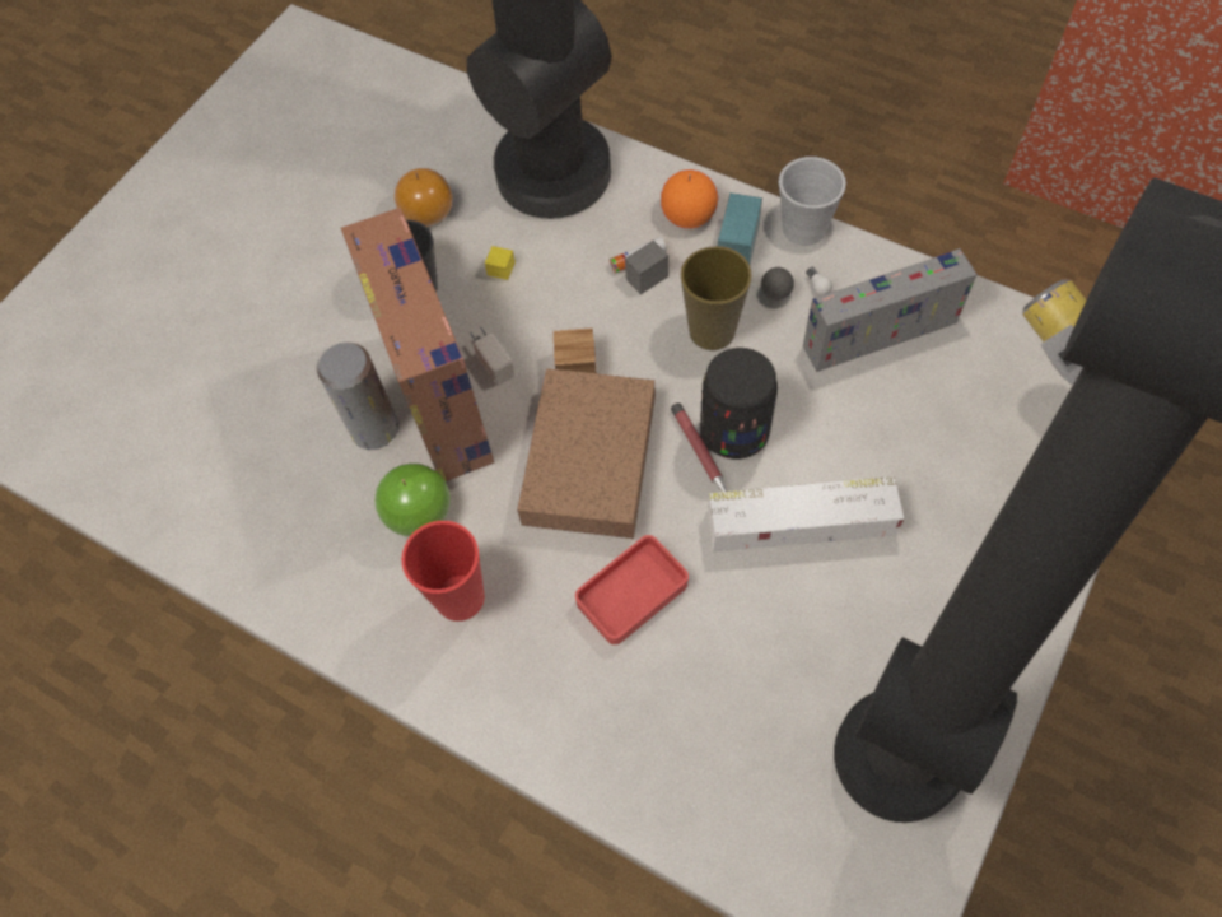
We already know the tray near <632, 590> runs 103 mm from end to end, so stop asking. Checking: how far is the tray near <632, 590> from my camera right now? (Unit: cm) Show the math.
Physical size = 10.3 cm (your figure)
Edge pixels: (591, 622), (671, 556)
Size in the image = sqrt((671 - 591)^2 + (622 - 556)^2) = 104 px
Focal length: about 1090 px
Depth = focal length * physical size / size in the image = 1090 * 10.3 / 104 = 108.0 cm
